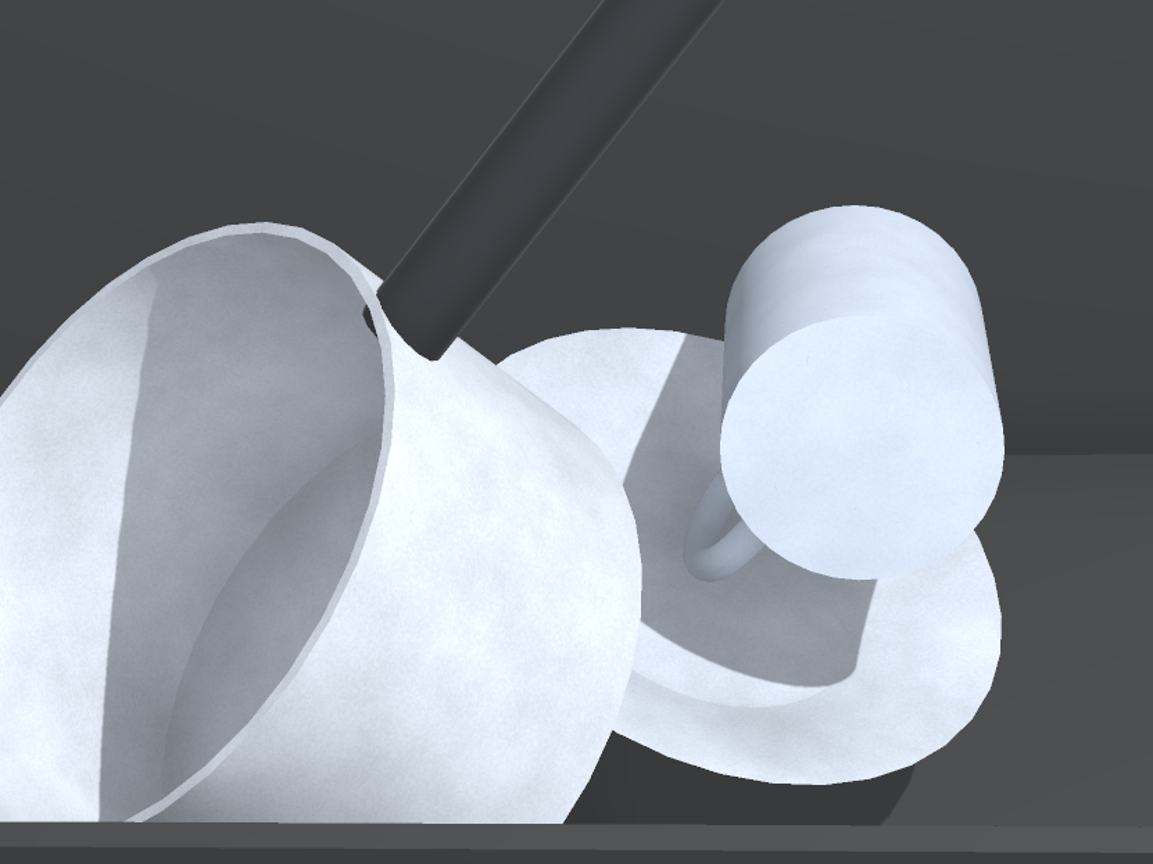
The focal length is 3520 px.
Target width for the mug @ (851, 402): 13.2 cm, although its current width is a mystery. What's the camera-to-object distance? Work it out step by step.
Physical size ≈ 7.8 cm
Opposite edges: (723, 381), (1002, 432)
Apparent size = √((1002 - 723)² + (432 - 381)²) = 284 px
Distance from the camera = focal length × physical size / apparent size = 3520 × 7.8 / 284 = 96.7 cm
